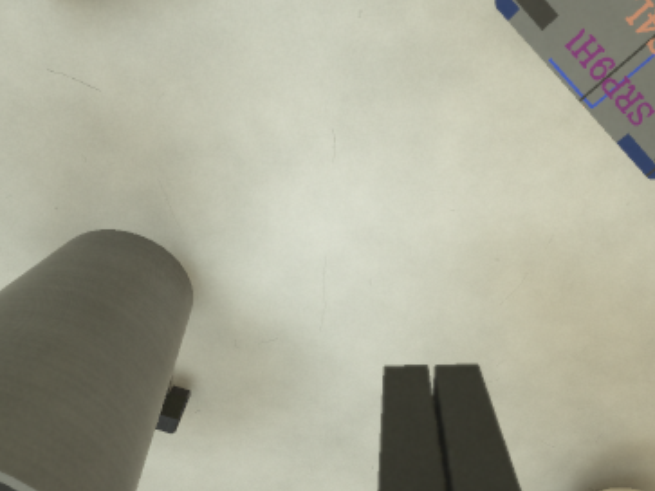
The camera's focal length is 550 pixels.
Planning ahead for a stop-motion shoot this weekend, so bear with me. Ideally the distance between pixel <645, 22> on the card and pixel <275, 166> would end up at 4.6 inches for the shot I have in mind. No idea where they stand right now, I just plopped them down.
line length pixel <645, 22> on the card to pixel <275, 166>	5 inches.
